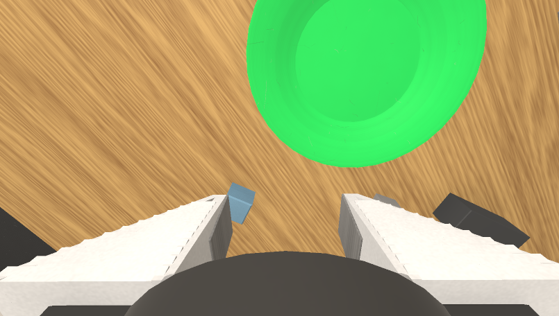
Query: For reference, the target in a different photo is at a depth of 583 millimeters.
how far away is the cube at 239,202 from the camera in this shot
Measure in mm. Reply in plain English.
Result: That's 258 mm.
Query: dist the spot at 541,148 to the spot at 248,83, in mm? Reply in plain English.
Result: It comes to 321 mm.
